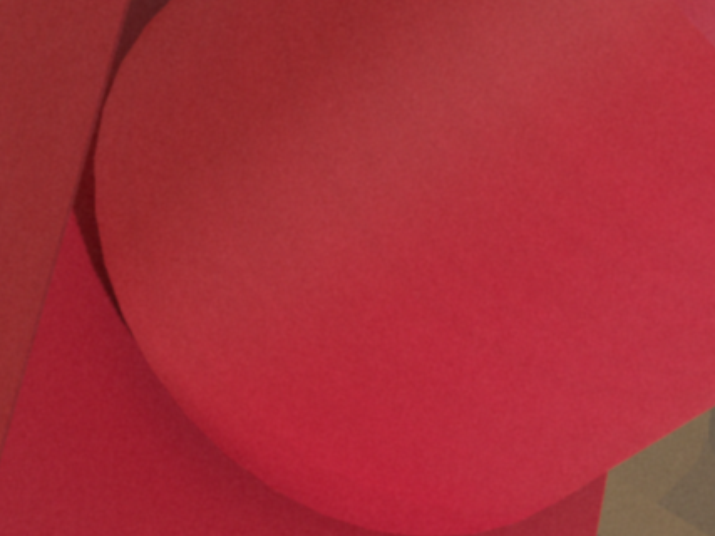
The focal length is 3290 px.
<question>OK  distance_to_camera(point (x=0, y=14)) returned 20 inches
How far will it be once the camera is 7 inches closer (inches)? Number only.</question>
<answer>13</answer>
